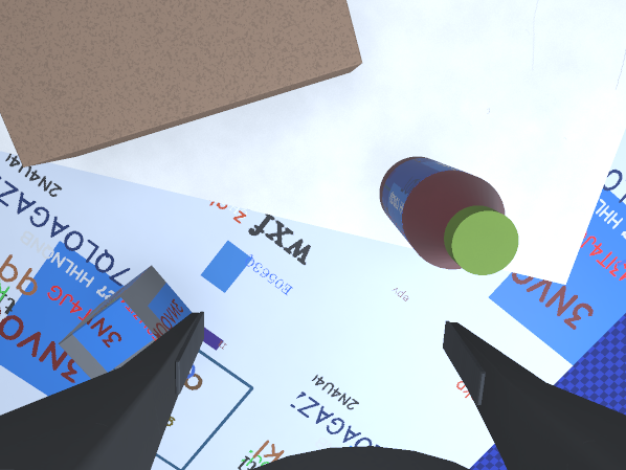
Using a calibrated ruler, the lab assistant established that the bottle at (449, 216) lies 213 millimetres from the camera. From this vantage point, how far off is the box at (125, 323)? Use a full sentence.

Measured from the camera, the box at (125, 323) is 276 millimetres away.

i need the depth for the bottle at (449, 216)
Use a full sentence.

The scene depth at the bottle at (449, 216) is 213 millimetres.

